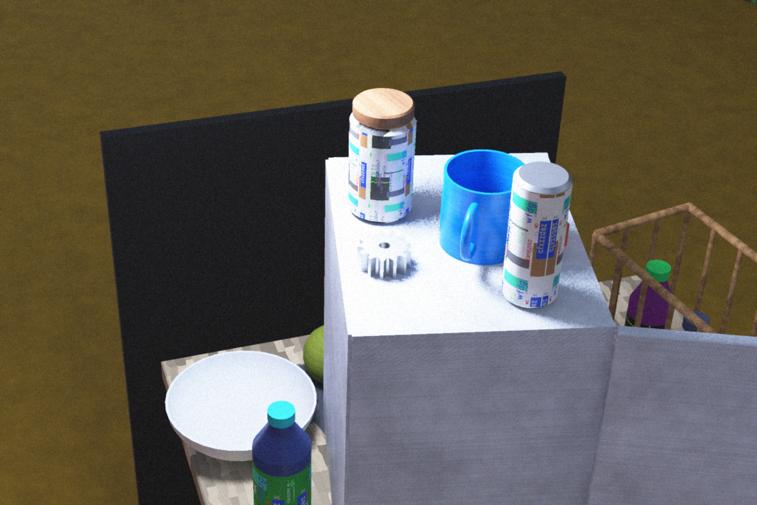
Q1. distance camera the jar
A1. Looks like 1.28 m.

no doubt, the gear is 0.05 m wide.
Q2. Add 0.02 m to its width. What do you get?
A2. That comes to 0.07 m.

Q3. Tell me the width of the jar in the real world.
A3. 0.06 m

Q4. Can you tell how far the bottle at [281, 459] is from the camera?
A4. The depth is 1.37 m.

